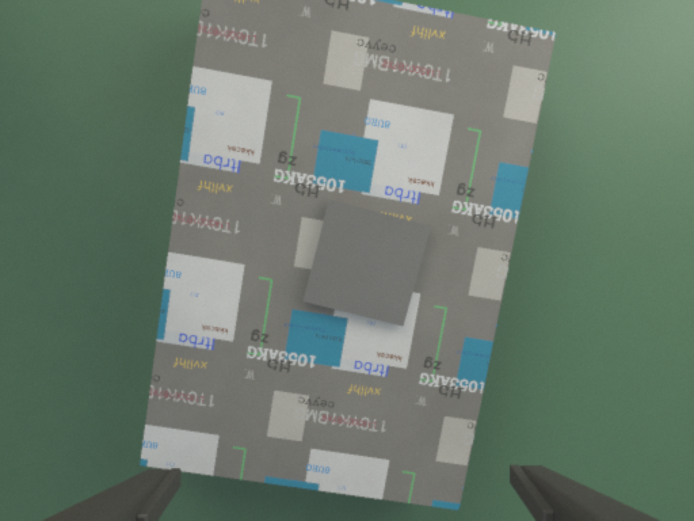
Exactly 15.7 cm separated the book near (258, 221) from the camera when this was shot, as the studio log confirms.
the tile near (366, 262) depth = 15.7 cm
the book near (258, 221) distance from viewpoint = 15.7 cm
